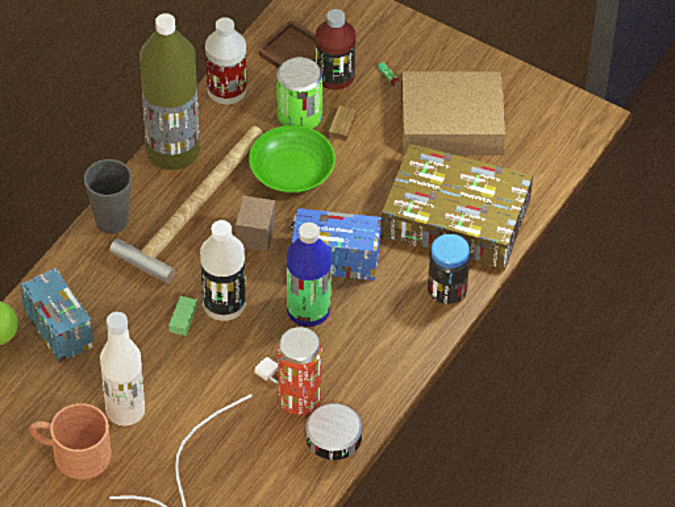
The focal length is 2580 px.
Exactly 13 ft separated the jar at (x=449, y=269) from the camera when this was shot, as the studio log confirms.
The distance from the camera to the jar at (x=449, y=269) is 13 ft.
